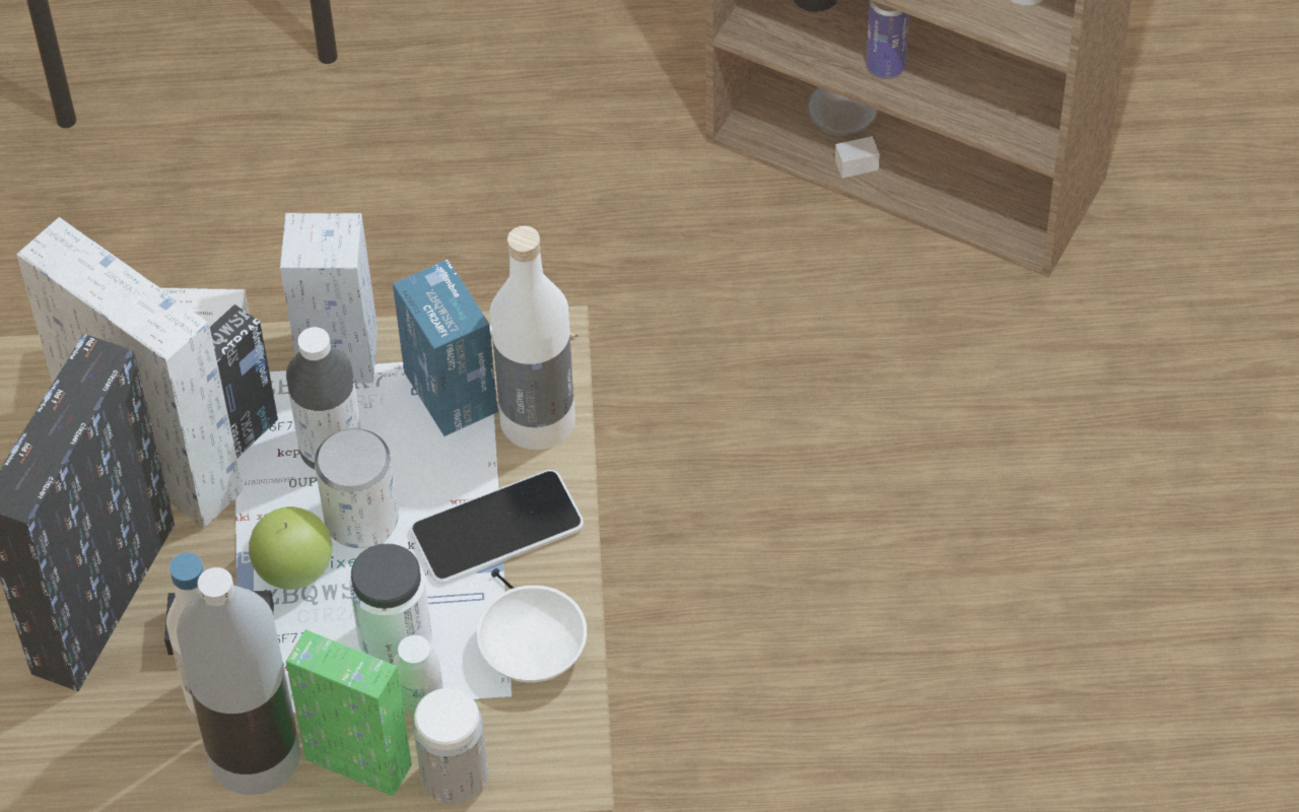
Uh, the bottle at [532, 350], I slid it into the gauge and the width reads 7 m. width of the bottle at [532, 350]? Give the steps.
7 m can't be right, so I'll go by the picture.
Distance ≈ 338.9 cm
Endpoints: (492, 341), (569, 334)
Size in the image = √((569 − 492)² + (341 − 334)²) = 77 px
Focal length ≈ 3490 px
Actual size = distance × size in the image / focal length = 338.9 × 77 / 3490 = 7.5 cm
